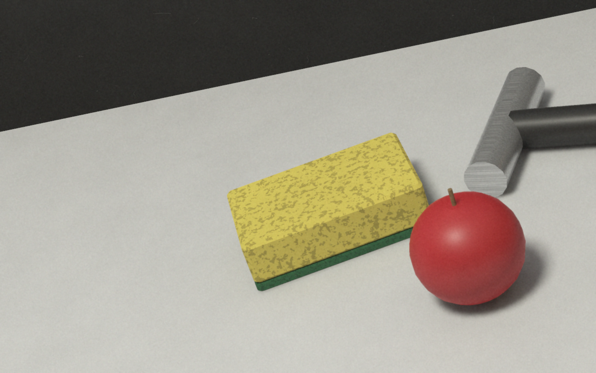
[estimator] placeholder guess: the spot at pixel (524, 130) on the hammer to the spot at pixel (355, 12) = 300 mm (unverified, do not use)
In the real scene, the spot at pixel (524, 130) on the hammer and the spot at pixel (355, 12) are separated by 407 mm, point to point.
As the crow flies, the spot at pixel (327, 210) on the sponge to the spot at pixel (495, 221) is 127 mm.
